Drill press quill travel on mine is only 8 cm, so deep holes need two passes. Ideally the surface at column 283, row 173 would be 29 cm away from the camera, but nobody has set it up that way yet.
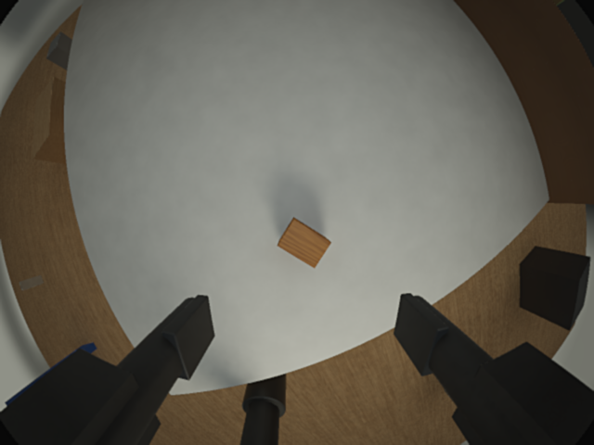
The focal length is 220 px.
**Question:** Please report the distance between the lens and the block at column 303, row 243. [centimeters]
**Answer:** 28 cm

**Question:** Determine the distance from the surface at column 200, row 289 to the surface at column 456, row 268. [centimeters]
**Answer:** 47 cm

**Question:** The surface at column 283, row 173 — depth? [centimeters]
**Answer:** 32 cm

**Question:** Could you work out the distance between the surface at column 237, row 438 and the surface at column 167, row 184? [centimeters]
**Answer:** 243 cm

